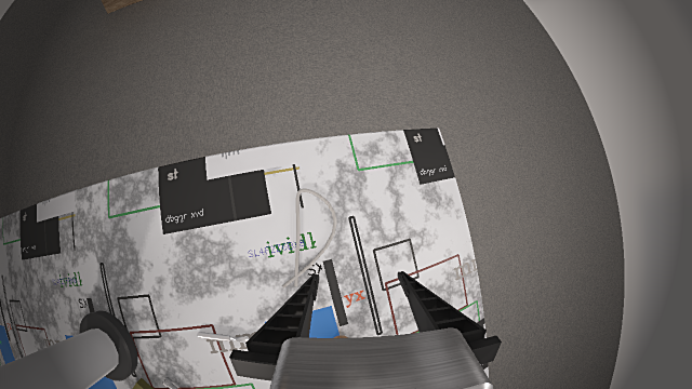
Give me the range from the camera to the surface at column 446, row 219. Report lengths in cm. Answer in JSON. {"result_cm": 31.8}
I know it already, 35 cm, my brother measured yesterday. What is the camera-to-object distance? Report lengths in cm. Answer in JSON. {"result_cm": 35}
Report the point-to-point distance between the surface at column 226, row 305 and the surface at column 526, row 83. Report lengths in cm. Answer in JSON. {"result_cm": 268.1}
